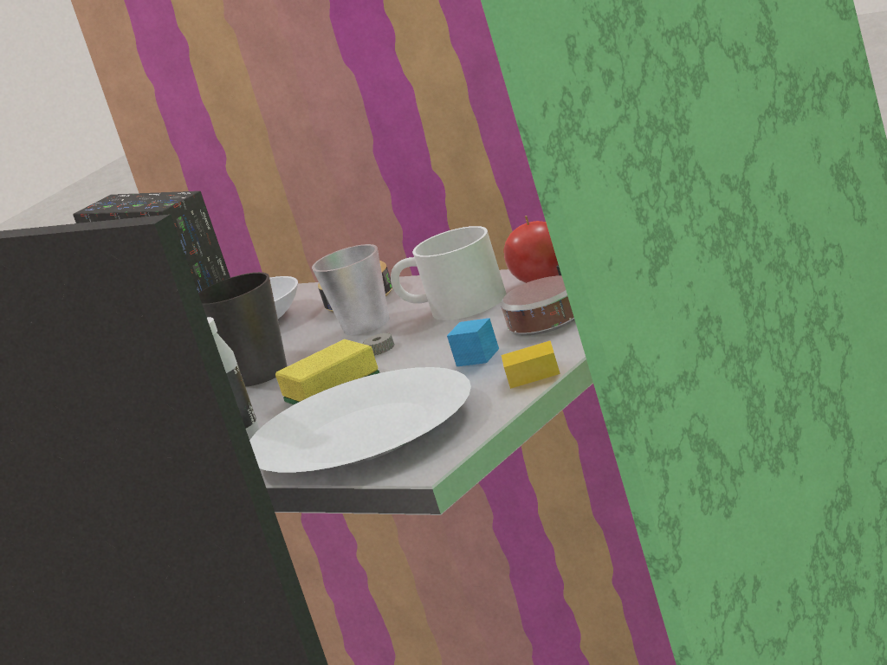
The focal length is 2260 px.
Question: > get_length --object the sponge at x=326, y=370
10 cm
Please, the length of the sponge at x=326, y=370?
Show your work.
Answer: Physical span = 10.0 cm (given)
There's nothing to calculate: the length is 10.0 cm.
